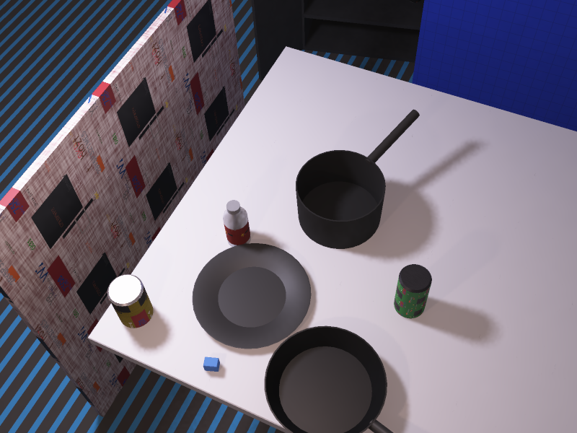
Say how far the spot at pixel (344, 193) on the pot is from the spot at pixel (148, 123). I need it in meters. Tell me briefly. ~0.53 m
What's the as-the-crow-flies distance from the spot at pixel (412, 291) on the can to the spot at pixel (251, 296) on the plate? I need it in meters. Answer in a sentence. I get 0.36 m.
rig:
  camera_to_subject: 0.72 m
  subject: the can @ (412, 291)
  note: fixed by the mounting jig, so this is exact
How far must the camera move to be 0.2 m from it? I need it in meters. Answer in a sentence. It works out to 0.52 m.
